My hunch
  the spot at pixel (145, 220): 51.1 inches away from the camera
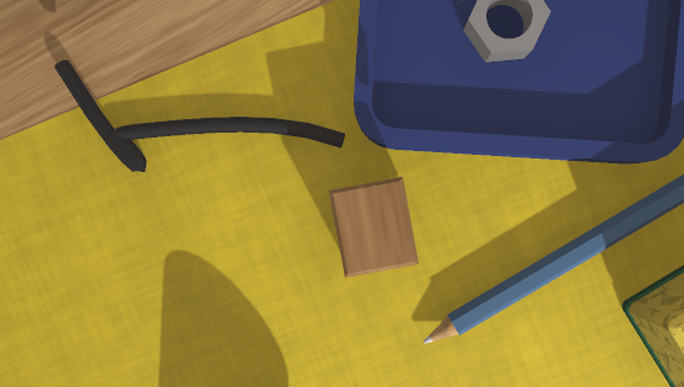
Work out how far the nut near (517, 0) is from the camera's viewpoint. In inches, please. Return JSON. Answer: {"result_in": 8.6}
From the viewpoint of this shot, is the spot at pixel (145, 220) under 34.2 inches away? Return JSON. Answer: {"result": true}
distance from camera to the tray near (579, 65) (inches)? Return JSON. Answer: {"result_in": 8.8}
